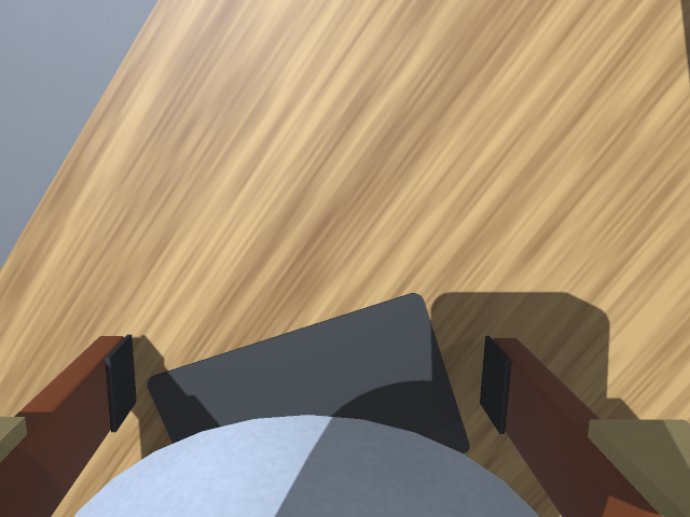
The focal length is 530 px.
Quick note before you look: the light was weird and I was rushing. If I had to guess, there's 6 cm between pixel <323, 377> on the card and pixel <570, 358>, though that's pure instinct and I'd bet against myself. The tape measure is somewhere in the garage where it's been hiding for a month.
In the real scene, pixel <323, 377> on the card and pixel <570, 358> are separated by 7 cm, point to point.
